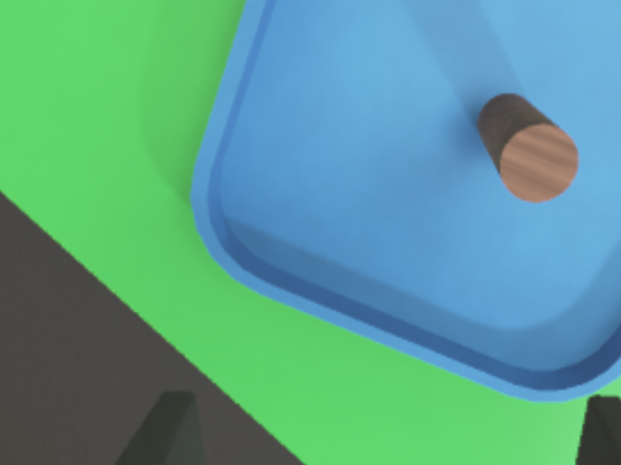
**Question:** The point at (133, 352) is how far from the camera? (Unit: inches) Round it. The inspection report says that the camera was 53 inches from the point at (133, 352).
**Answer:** 53 inches.

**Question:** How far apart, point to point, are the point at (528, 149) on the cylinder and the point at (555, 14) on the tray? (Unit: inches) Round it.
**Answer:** 4 inches.

